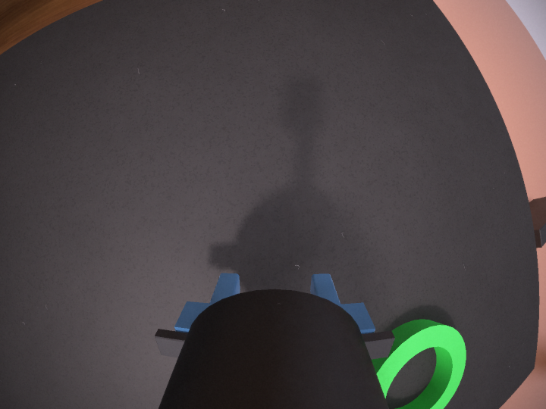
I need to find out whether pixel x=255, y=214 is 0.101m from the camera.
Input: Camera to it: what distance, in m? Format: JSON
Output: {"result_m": 0.183}
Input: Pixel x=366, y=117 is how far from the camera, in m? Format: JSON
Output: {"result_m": 0.209}
